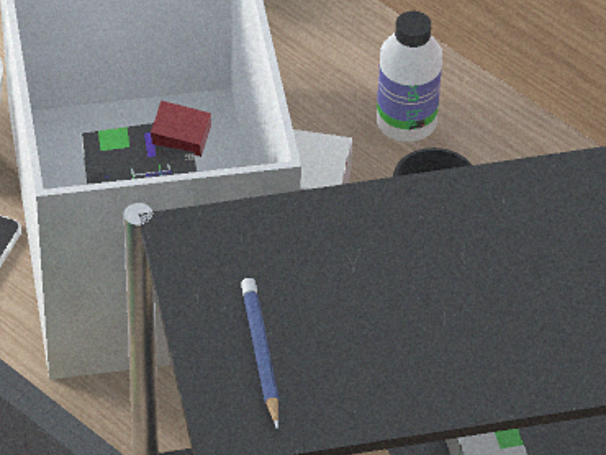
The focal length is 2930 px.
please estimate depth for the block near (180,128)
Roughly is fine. 228 centimetres
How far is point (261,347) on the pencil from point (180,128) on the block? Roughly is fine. 35 centimetres
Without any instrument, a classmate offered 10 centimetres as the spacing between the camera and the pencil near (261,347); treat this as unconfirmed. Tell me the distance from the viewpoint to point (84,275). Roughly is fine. 225 centimetres
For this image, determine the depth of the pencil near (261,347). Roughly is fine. 198 centimetres
